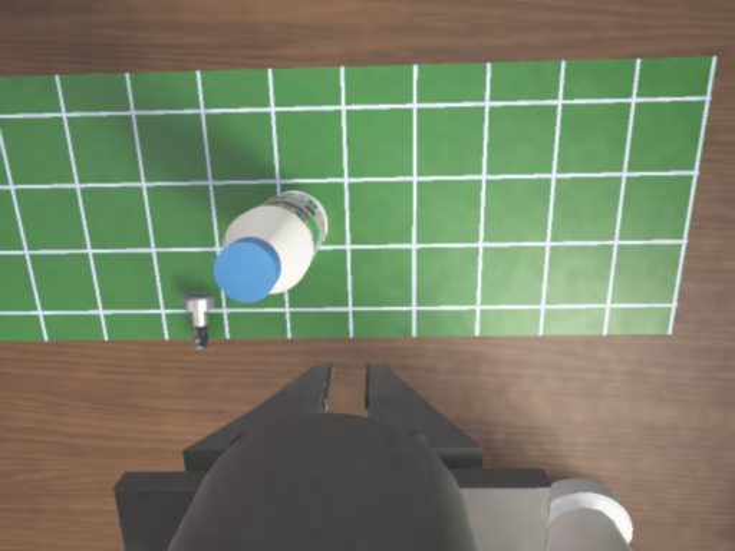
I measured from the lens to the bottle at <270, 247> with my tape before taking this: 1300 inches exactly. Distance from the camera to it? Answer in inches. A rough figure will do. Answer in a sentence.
That 1300 inches doesn't fit this picture. I'd estimate 9 inches.
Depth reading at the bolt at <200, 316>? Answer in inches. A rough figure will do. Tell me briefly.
Around 14 inches.
